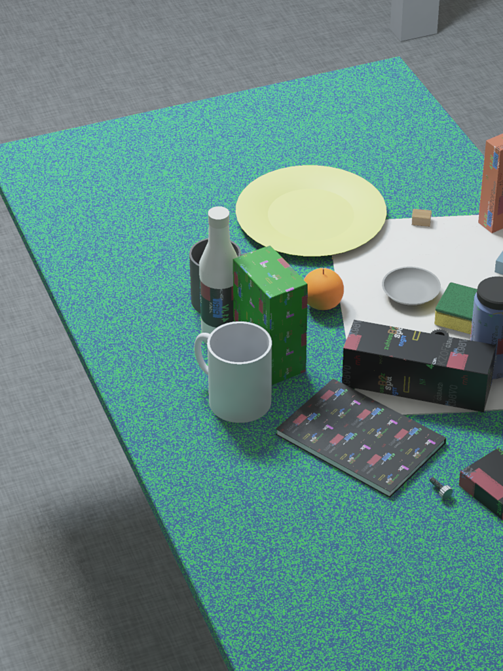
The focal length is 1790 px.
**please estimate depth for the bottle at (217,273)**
2.6 m

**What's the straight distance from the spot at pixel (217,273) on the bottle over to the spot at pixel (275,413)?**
0.22 m

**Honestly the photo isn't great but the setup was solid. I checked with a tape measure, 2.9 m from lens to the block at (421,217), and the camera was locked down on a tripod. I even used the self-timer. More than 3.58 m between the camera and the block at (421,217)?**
nope

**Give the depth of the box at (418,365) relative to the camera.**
2.55 m

